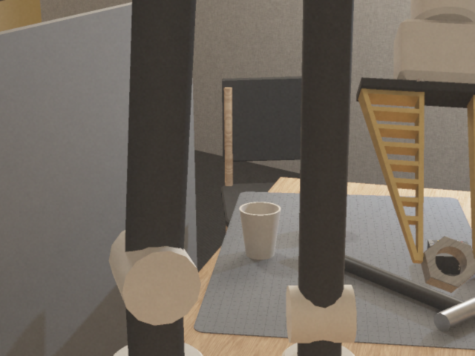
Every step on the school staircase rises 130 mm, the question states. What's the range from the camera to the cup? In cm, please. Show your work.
Real size: about 5.7 cm
Endpoints: (243, 230), (277, 230)
Apparent size = 277 - 243 = 34 px
Focal length: about 820 px
Depth = focal length * real size / apparent size = 820 * 5.7 / 34 = 137.5 cm
